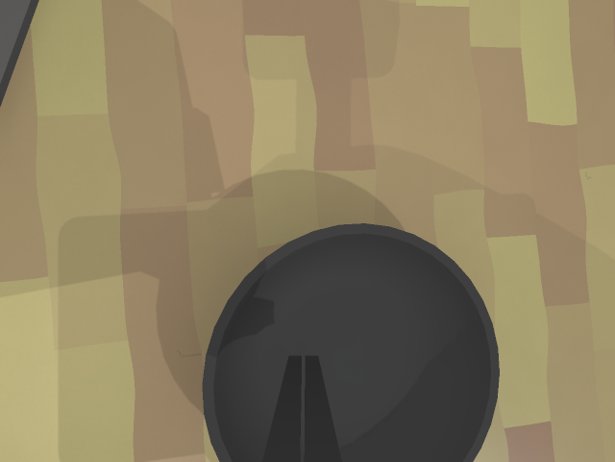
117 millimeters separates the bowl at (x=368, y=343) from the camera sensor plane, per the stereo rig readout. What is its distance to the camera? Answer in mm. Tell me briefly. The camera is 117 millimeters from the bowl at (x=368, y=343).
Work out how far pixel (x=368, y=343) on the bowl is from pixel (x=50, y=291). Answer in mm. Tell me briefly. 79 millimeters
